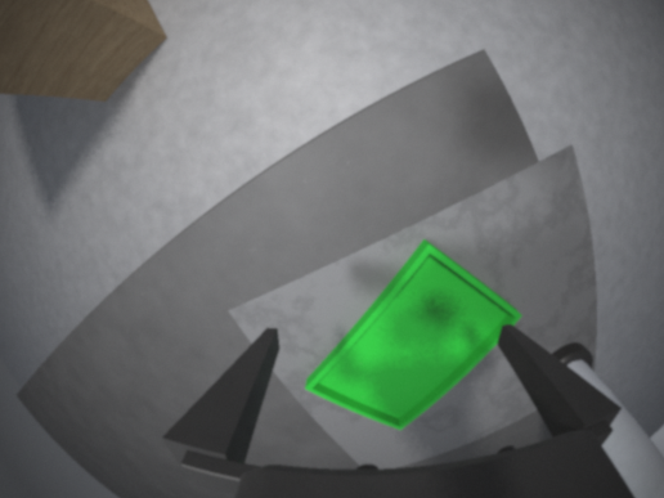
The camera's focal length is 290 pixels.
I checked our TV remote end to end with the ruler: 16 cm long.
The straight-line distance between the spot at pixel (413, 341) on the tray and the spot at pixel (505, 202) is 14.8 cm.
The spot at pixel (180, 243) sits 24.6 cm from the camera.
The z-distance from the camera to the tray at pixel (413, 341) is 25.7 cm.
